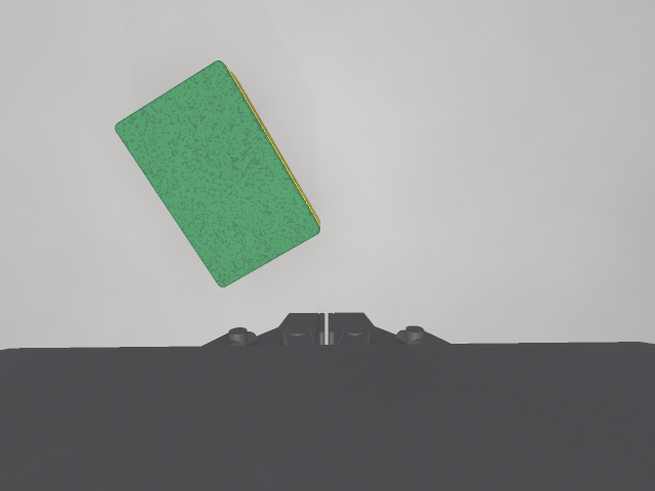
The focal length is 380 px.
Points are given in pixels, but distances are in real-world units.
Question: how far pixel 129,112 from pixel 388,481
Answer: Somewhere around 0.238 metres.

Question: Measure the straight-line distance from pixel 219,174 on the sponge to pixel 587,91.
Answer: Somewhere around 0.213 metres.

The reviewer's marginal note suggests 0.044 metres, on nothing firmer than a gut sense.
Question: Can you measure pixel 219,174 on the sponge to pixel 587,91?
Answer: Around 0.213 metres.

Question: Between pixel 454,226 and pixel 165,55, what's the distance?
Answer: About 0.193 metres, straight-line.

